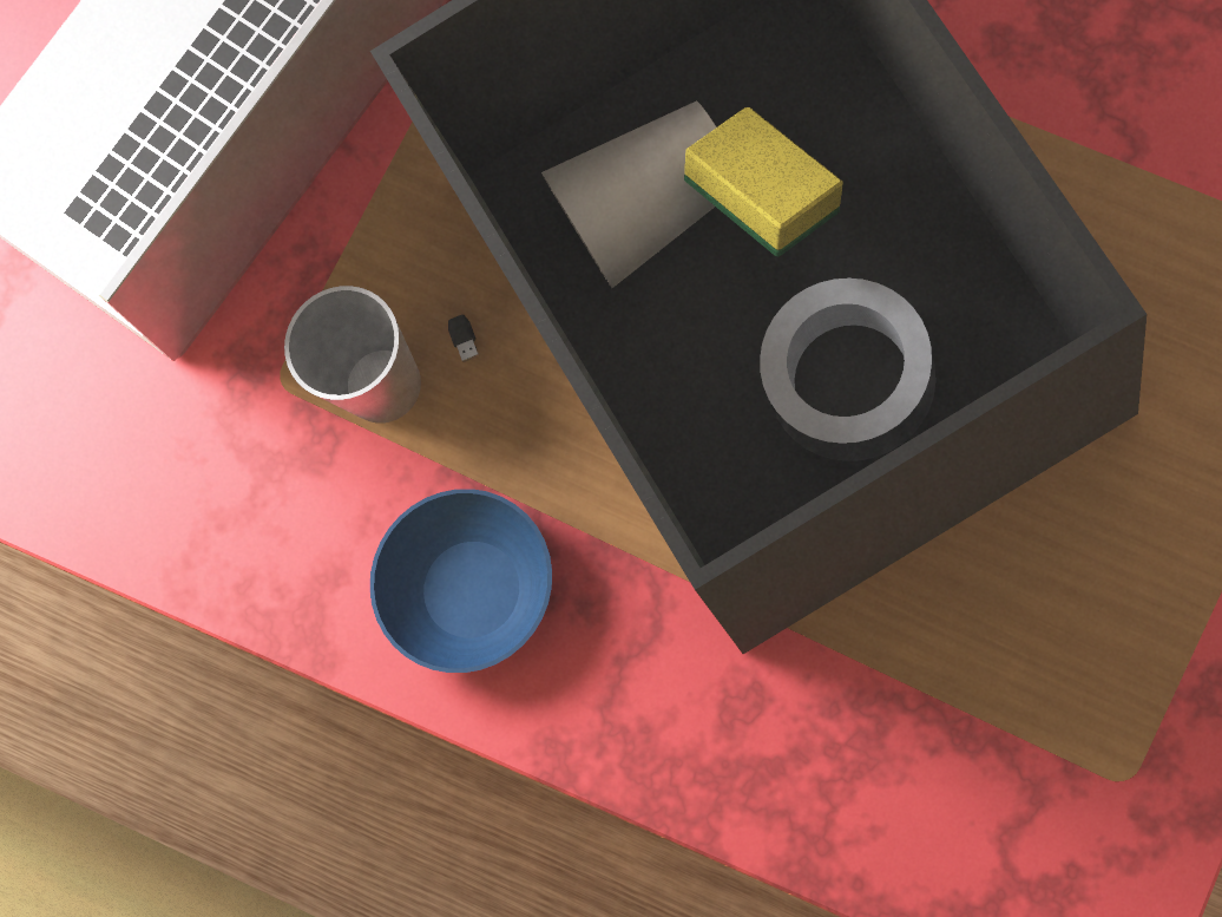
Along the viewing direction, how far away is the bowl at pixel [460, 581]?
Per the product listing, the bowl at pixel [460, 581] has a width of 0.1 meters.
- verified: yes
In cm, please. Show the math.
Actual size ≈ 10.0 cm (as stated)
Edge pixels: (370, 580), (551, 580)
Apparent size = 551 - 370 = 181 px
Focal length ≈ 2530 px
Depth = focal length × actual size / apparent size = 2530 × 10.0 / 181 = 139.8 cm
